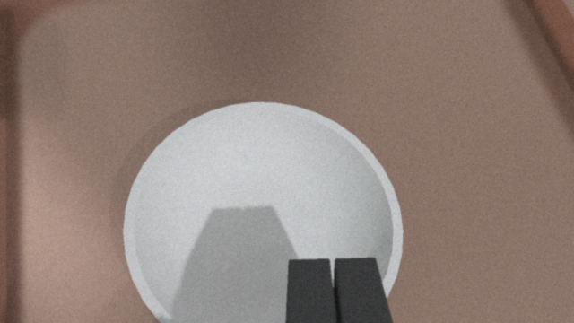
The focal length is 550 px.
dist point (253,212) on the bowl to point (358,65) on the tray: 8 centimeters
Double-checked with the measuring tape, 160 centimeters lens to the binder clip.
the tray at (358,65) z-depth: 22 centimeters
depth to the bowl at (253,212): 19 centimeters
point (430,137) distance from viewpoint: 21 centimeters
